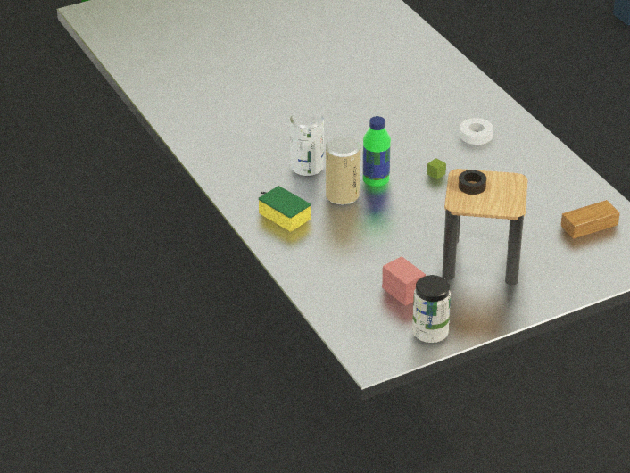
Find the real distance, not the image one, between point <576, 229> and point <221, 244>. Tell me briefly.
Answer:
approx 4.9ft
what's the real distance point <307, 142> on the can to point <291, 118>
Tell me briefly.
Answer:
Somewhere around 0.2ft.
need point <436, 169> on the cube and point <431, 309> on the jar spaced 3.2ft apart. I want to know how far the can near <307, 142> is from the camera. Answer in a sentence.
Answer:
Its depth is about 10.9ft.
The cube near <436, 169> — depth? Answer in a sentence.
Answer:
It's about 11ft away.
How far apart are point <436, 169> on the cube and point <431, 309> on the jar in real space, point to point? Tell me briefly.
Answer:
Close to 1.6ft.
